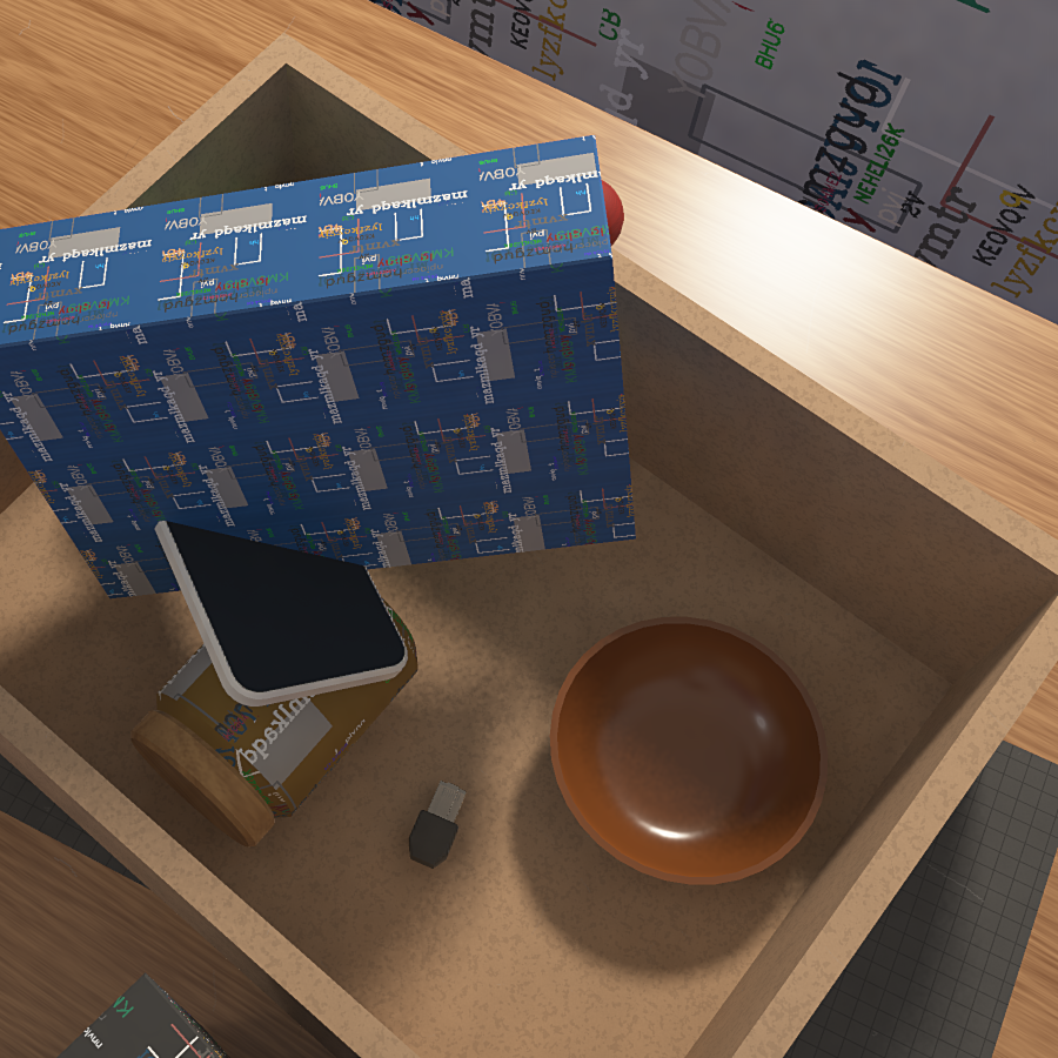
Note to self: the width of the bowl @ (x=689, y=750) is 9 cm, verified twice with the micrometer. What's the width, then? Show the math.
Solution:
True size = 9.0 cm, as given
There's nothing to calculate: the width is 9.0 cm.
